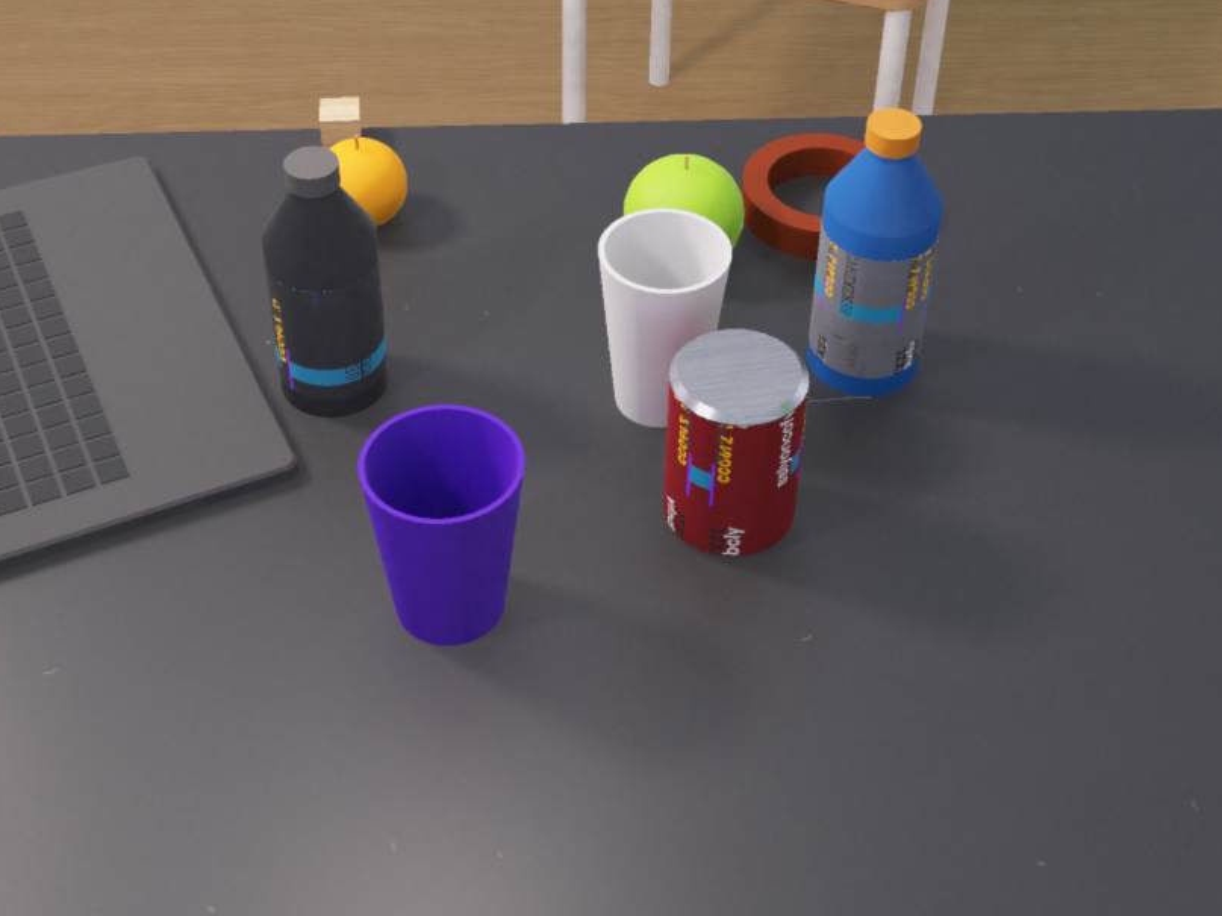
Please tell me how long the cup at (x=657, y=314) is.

0.128 m

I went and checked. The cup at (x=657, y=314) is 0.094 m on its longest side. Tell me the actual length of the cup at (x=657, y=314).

0.094 m

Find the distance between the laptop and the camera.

0.844 m

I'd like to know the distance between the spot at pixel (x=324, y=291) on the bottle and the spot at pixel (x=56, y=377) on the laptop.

0.139 m

